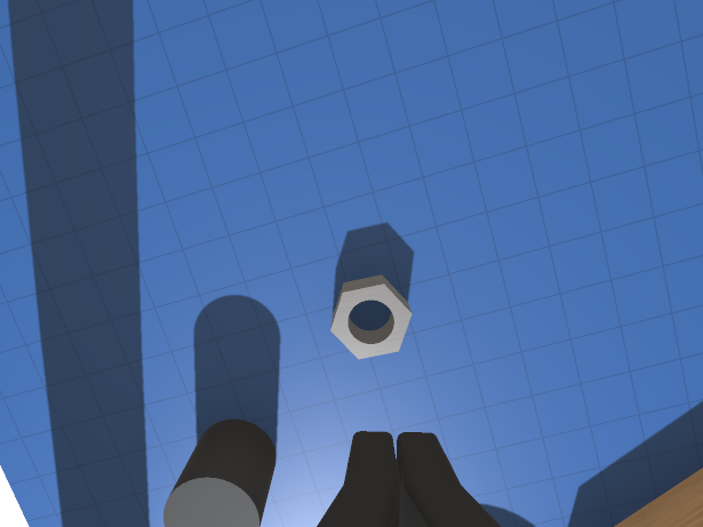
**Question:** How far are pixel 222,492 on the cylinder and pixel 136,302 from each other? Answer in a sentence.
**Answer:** The segment joining pixel 222,492 on the cylinder and pixel 136,302 has a length of 9.7 cm.

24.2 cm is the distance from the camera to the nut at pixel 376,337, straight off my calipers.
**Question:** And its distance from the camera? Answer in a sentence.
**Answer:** The camera depth at the nut at pixel 376,337 is 24.2 cm.

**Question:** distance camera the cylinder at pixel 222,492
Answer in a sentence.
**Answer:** Seen from the camera, the cylinder at pixel 222,492 lies at a depth of 21.9 cm.

